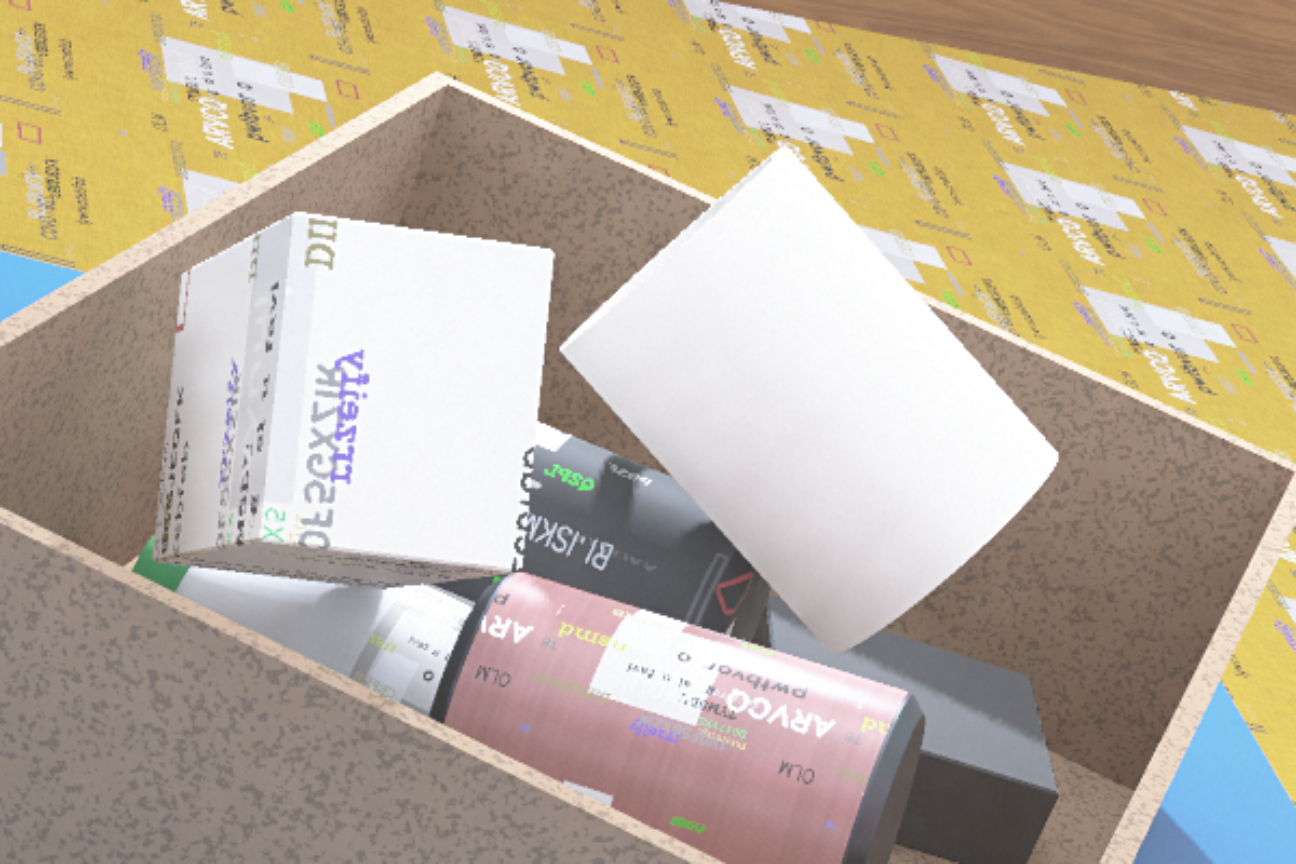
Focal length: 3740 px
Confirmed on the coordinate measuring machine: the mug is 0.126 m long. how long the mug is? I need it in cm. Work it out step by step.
True span = 12.6 cm, as given
Answer: 12.6 cm
